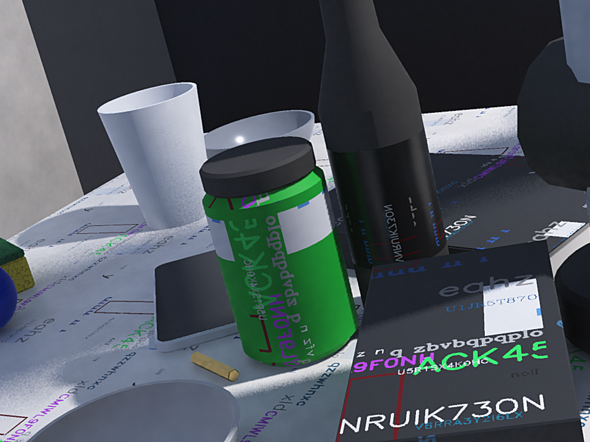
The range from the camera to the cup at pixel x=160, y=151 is 34.9 inches.
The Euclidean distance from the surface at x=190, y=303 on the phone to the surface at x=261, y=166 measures 7.1 inches.
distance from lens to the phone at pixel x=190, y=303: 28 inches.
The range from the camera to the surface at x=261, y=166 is 22.2 inches.
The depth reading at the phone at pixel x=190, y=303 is 28 inches.
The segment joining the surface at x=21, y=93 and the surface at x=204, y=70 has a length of 134.7 inches.
